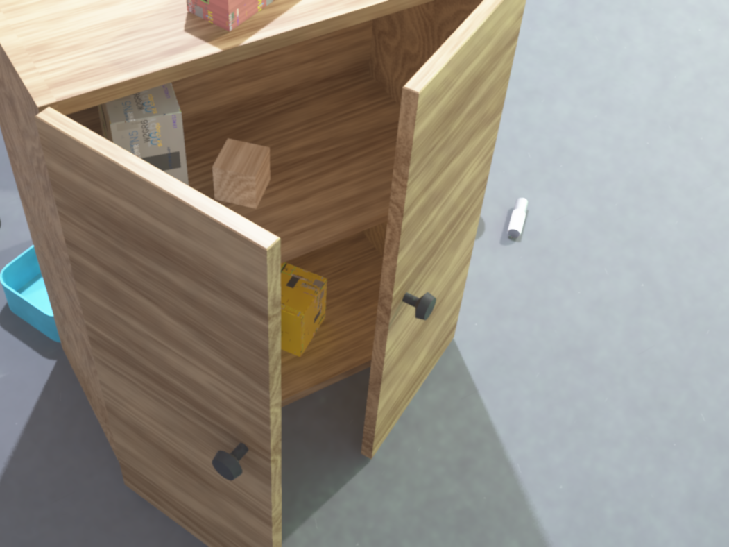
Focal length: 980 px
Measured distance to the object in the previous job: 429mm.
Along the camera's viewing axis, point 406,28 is 1052mm out.
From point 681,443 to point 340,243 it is 502mm.
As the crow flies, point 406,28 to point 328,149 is 154mm.
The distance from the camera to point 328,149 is 1070mm.
